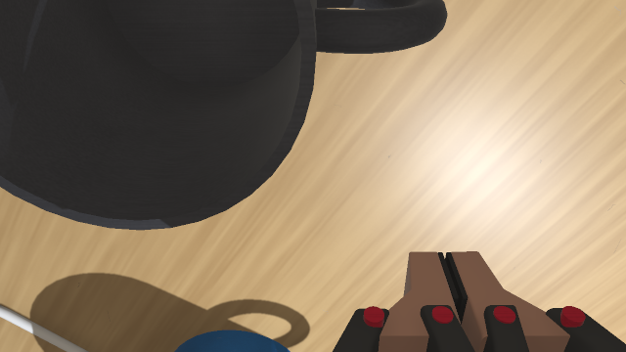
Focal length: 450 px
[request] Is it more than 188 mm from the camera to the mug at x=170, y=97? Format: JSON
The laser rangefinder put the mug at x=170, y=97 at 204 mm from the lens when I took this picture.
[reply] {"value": true}
